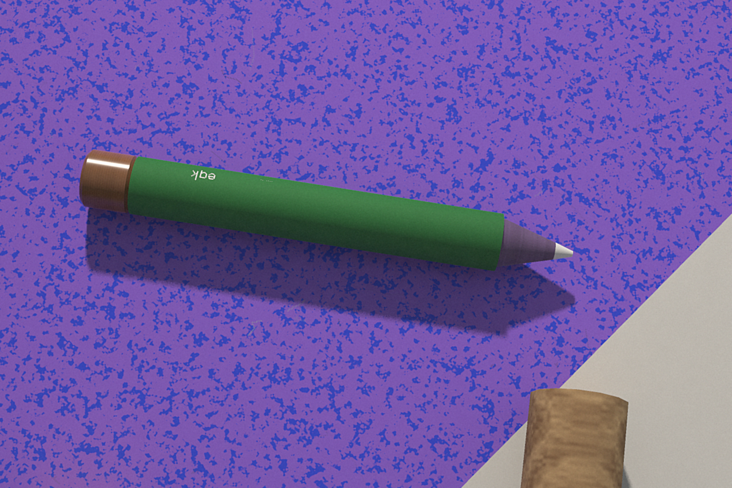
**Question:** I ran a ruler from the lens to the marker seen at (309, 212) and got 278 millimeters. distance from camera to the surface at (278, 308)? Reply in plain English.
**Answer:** 285 millimeters.

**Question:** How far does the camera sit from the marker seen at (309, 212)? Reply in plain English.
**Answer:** From what you told me, 278 millimeters.

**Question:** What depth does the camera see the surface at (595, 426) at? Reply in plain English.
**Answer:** That's 258 millimeters.

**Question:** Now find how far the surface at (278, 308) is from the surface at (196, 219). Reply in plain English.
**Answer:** It comes to 27 millimeters.

